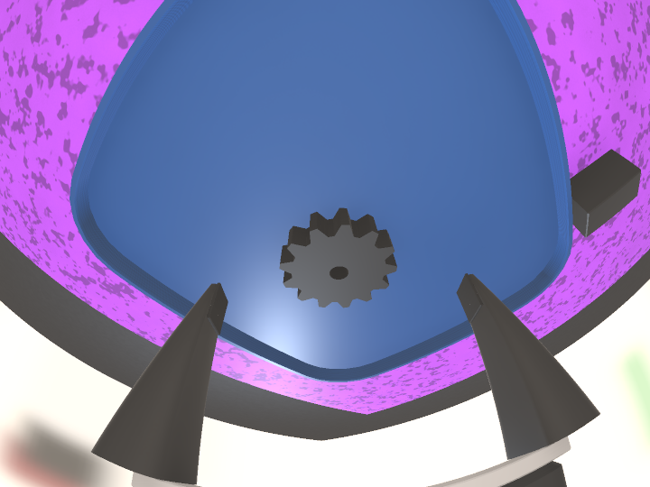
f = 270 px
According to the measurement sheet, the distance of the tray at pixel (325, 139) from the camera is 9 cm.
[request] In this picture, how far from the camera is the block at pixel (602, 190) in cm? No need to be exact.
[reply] 8
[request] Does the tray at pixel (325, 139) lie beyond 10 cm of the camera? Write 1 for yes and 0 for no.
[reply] 0
